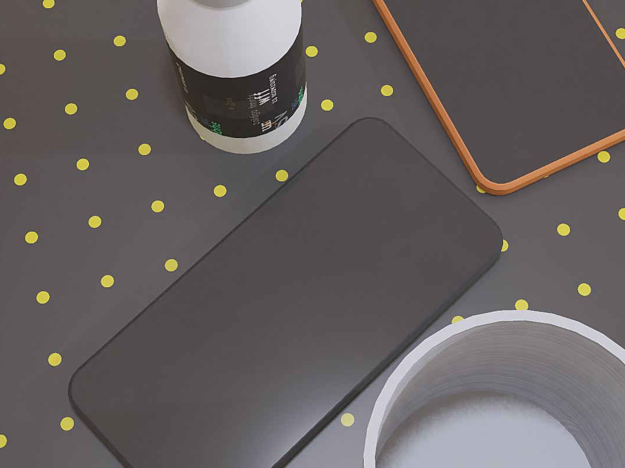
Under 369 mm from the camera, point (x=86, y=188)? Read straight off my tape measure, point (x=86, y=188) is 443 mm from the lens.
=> nope
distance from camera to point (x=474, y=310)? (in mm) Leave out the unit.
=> 424
